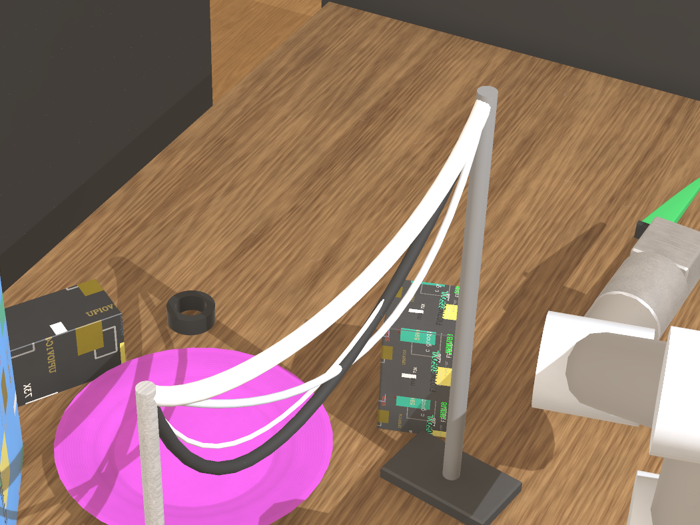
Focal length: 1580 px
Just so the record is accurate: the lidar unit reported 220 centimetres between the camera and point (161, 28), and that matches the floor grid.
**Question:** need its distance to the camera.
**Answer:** 220 centimetres.

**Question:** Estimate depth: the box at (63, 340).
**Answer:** 150 centimetres.

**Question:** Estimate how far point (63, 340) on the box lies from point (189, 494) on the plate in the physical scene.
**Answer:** 20 centimetres.

